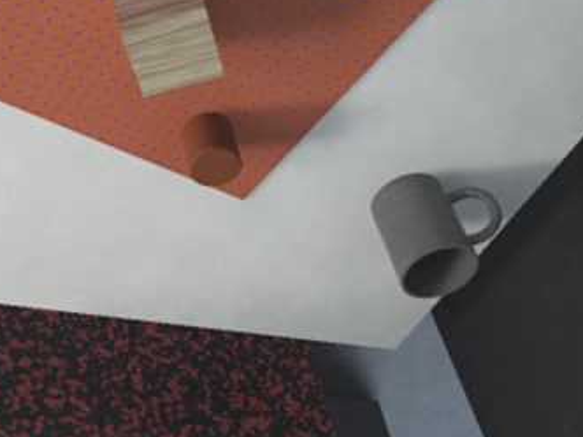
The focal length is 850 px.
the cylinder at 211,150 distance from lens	62.9 cm
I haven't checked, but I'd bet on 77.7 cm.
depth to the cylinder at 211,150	62.9 cm
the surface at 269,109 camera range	67.1 cm
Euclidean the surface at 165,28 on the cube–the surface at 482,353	61.3 cm
